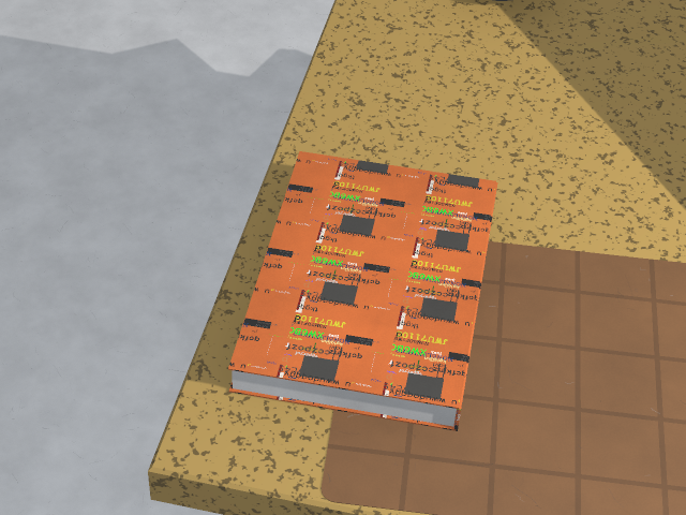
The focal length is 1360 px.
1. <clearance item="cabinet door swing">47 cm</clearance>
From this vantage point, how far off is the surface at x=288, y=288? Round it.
Measured from the camera, the surface at x=288, y=288 is 78 cm away.
